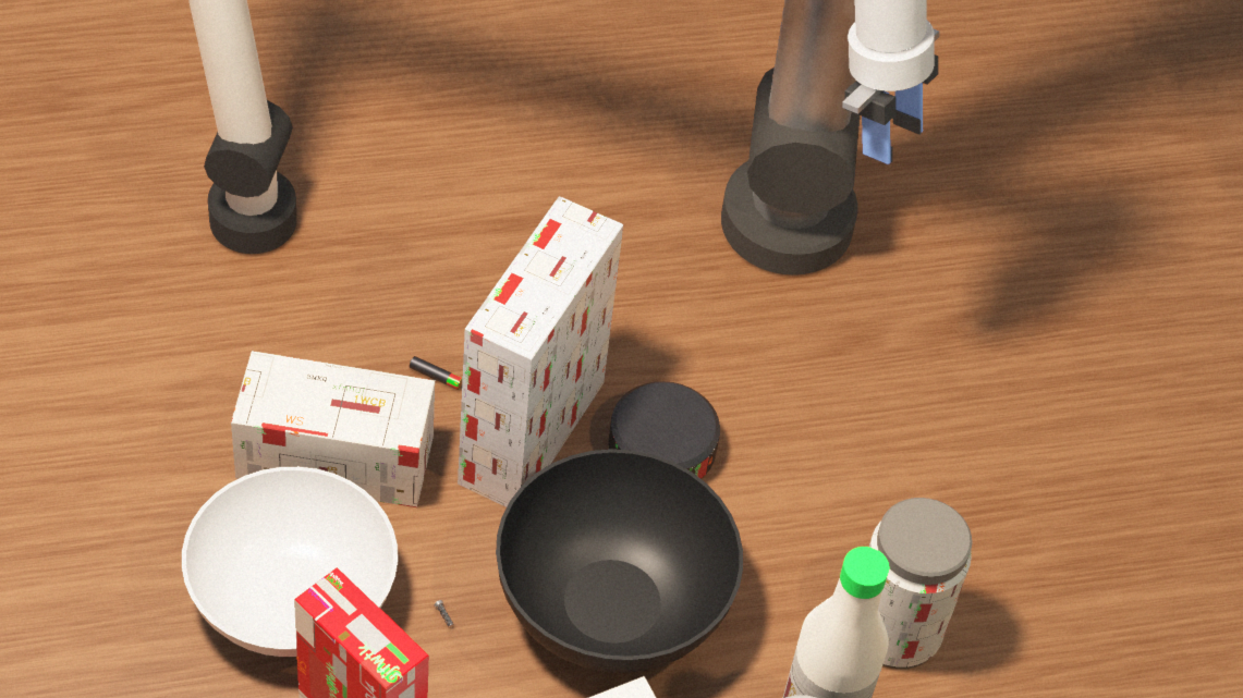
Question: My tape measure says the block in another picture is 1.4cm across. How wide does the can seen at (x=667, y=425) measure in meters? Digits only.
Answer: 0.08

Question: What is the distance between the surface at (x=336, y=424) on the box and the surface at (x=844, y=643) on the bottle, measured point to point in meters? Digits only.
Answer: 0.43

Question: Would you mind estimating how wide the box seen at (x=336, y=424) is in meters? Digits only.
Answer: 0.08

